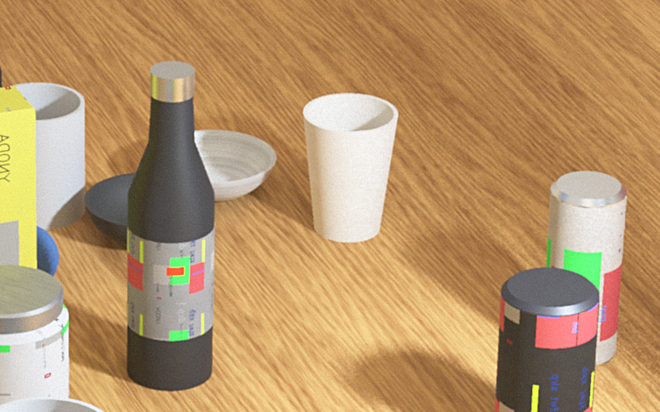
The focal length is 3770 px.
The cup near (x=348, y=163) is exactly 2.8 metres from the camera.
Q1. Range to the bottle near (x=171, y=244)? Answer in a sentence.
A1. The camera is 2.57 metres from the bottle near (x=171, y=244).

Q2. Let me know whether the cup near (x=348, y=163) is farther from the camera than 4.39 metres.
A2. Nope

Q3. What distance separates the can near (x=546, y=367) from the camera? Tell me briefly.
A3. 2.5 metres from the camera.

